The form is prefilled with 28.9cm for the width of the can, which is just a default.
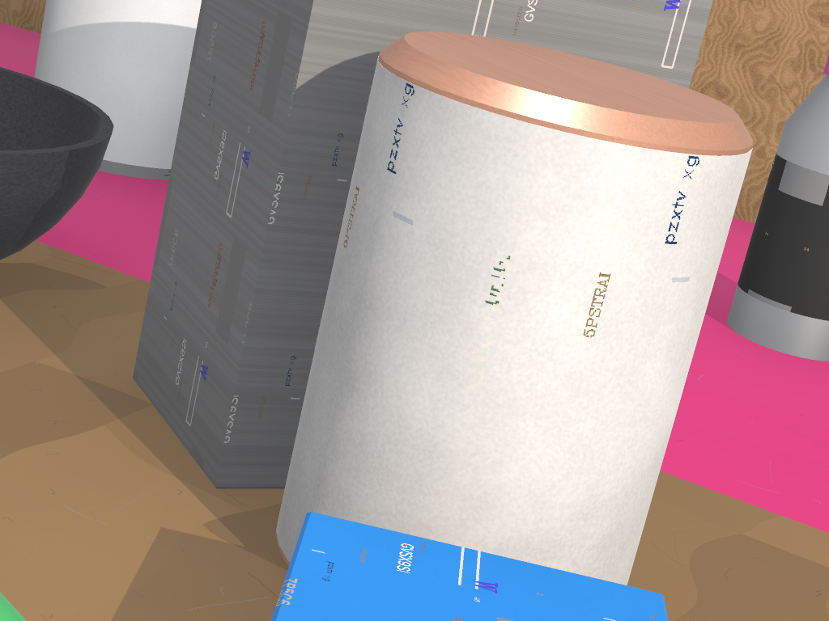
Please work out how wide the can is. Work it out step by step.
Distance ≈ 31.8 cm
Edge pixels: (328, 287), (689, 365)
Apparent size = √((689 - 328)² + (365 - 287)²) = 369 px
Focal length ≈ 1640 px
Actual size = distance × apparent size / focal length = 31.8 × 369 / 1640 = 7.2 cm
